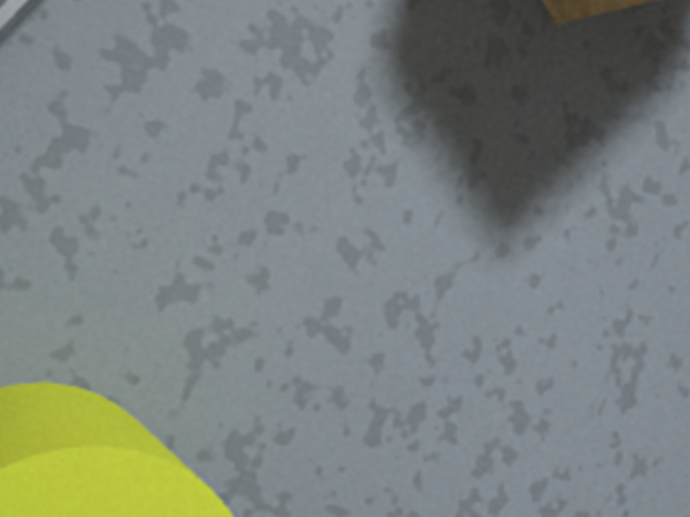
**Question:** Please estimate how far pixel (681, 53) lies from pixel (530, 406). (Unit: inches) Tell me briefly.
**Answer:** ~3.5 in

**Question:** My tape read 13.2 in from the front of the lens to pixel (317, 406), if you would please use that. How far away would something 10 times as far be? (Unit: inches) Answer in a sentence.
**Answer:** That would be 132 in.

